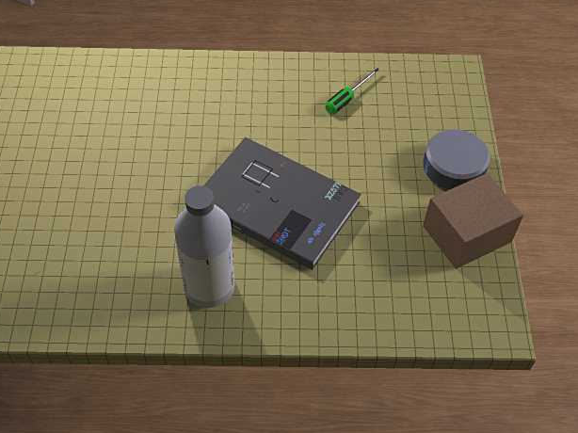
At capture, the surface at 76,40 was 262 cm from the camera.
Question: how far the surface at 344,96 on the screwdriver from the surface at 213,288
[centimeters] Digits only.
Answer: 44

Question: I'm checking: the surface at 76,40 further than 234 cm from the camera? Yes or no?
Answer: yes

